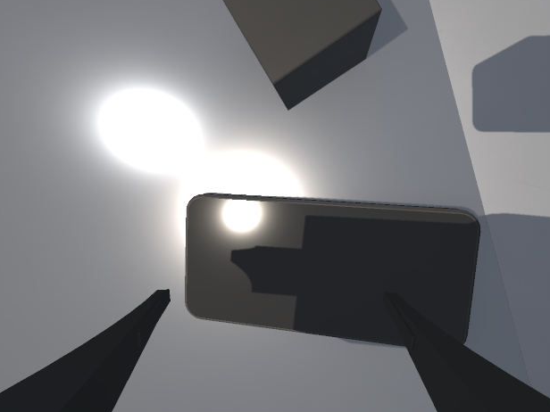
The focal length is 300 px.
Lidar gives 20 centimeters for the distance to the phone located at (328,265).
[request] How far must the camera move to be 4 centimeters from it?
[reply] 16 centimeters
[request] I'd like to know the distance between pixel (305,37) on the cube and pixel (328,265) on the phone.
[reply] approximately 13.6 centimeters
